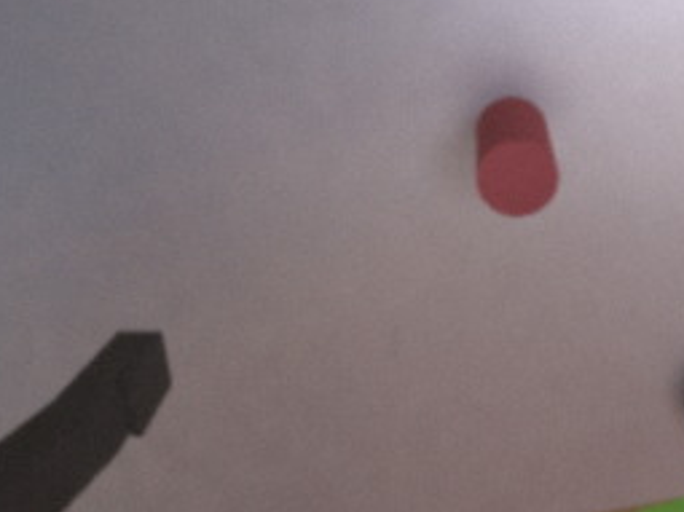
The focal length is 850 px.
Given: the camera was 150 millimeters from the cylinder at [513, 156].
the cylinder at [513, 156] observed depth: 150 millimeters.
